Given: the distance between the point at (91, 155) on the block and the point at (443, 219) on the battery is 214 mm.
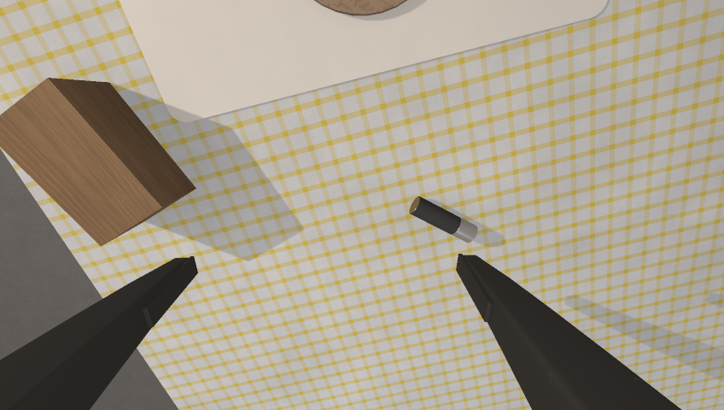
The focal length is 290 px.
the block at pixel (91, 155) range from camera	161 mm
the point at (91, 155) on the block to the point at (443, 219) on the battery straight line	214 mm
